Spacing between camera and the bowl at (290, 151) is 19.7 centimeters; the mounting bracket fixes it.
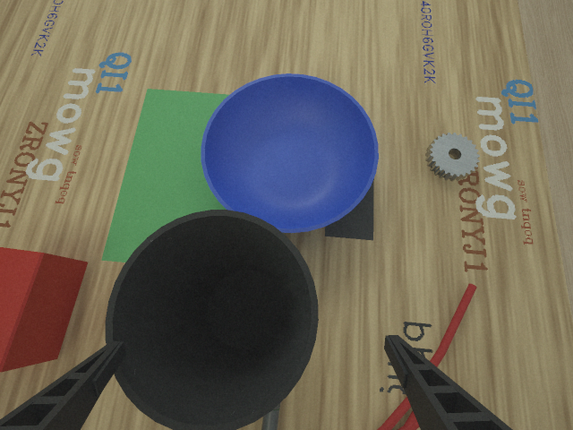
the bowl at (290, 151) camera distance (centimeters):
19.7
